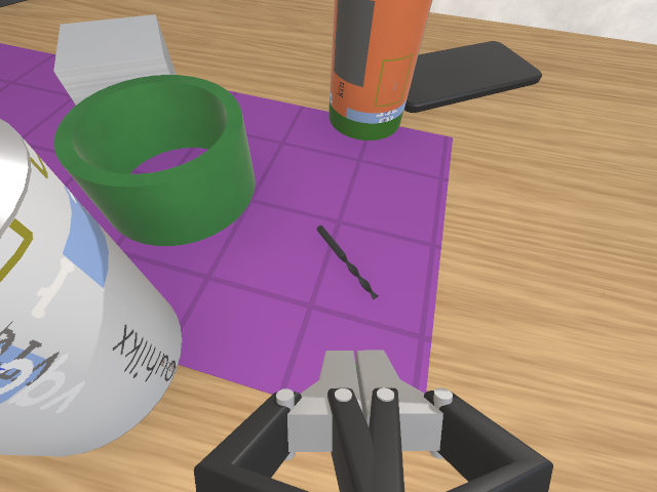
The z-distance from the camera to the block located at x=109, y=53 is 19.1 centimeters.
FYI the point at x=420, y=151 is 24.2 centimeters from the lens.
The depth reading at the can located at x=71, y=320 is 8.4 centimeters.
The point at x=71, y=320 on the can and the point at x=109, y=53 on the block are 18 centimeters apart.
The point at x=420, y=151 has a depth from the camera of 24.2 centimeters.
